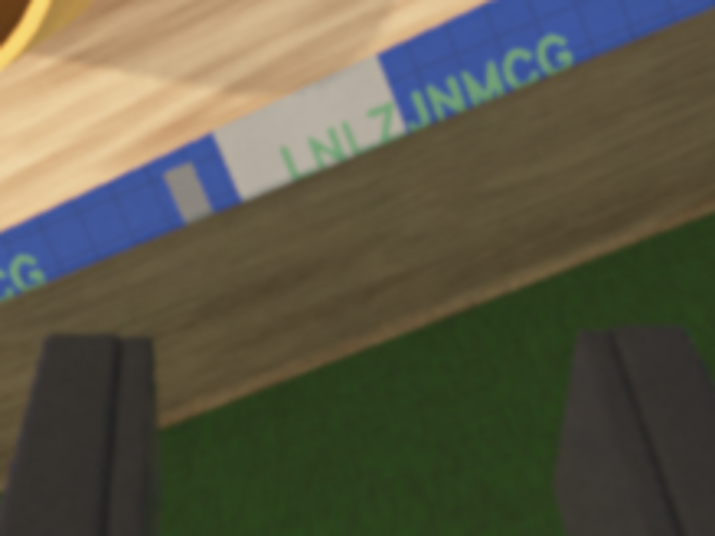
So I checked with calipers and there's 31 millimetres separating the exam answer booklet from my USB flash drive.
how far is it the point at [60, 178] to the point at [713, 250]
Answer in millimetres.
736 millimetres
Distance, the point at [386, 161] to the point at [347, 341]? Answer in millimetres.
145 millimetres
